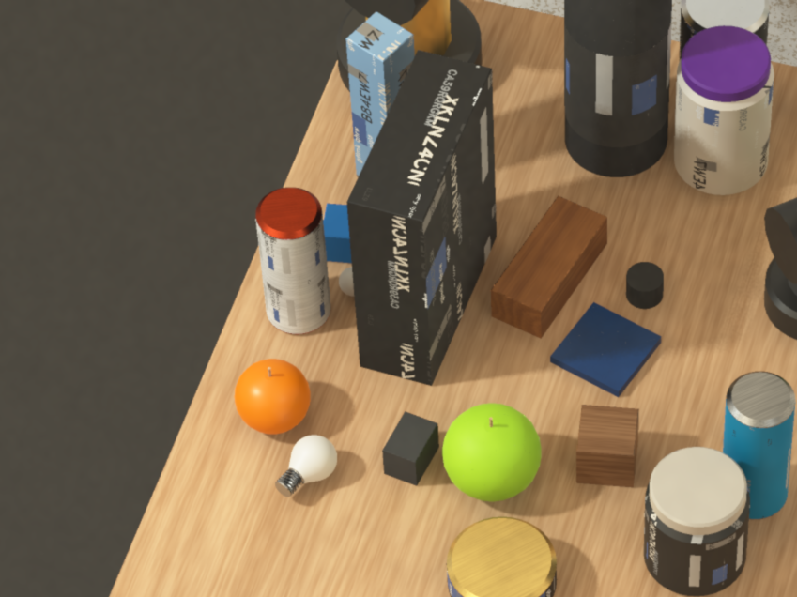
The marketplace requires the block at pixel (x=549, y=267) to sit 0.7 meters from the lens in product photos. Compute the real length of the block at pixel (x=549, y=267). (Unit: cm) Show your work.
Depth ≈ 299.2 cm
Opposite edges: (509, 323), (588, 209)
Apparent span = sqrt((588 - 509)^2 + (323 - 209)^2) = 139 px
Focal length ≈ 3650 px
Real span = depth * apparent span / focal length = 299.2 * 139 / 3650 = 11.4 cm
